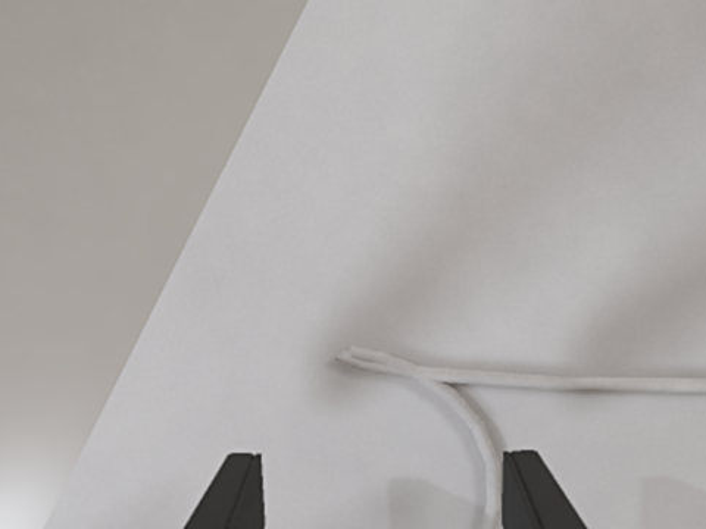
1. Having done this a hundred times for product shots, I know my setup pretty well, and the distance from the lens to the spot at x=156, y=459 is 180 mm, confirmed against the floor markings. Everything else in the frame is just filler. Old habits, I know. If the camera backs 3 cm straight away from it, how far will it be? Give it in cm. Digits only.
21
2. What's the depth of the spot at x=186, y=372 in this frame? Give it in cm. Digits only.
17.4
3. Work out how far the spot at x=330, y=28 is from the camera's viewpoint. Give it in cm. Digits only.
15.4
